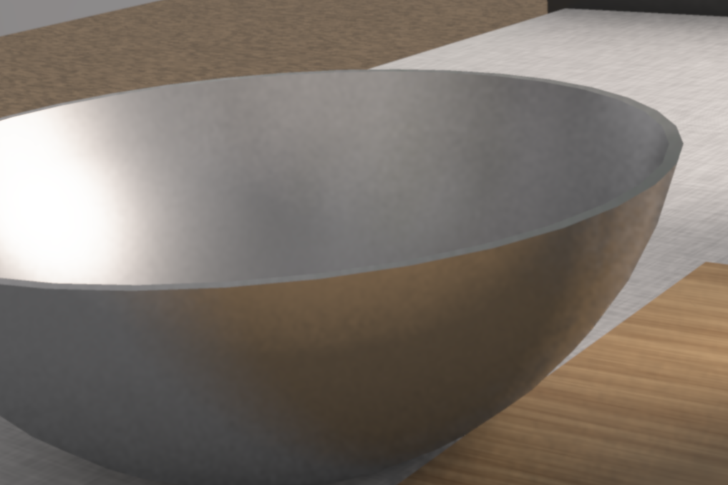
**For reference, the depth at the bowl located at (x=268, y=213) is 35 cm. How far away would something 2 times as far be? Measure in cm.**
Going by the figure you gave, it's 70 cm.

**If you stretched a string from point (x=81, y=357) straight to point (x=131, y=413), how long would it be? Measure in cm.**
Straight line: 1.3 cm.

